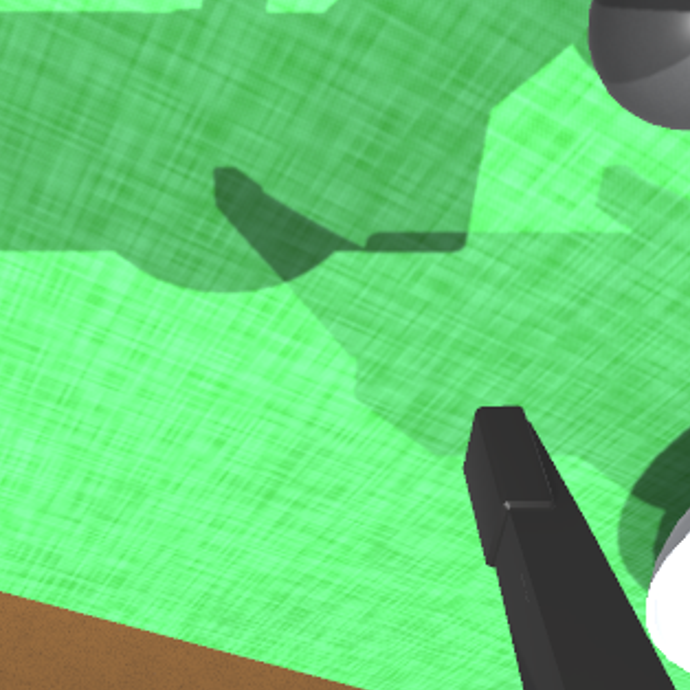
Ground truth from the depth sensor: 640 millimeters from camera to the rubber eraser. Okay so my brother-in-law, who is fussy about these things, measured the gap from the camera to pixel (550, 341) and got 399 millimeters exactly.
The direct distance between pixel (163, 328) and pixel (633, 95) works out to 206 millimeters.
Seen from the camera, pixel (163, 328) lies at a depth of 381 millimeters.
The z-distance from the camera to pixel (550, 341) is 399 millimeters.
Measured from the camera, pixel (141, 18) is 292 millimeters away.
